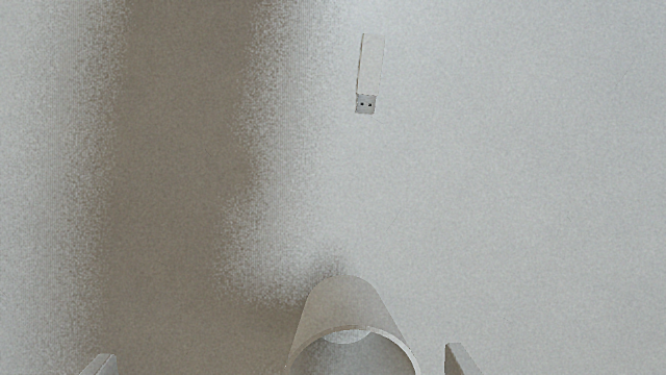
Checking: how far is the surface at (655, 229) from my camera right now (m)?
0.393
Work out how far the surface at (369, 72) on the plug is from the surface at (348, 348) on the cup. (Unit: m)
0.199
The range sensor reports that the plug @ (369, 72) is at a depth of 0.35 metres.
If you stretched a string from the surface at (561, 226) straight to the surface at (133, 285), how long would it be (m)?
0.311
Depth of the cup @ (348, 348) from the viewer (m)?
0.402
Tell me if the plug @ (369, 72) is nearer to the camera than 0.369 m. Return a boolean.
True
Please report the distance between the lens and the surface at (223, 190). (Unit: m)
0.376
